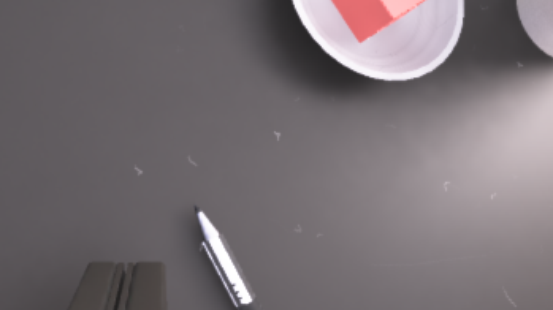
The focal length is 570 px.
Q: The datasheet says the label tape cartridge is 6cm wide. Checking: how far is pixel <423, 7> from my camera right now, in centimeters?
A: 27.3cm.
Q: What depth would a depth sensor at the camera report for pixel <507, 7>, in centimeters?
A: 30.2cm.
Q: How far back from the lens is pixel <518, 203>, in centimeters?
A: 27.9cm.
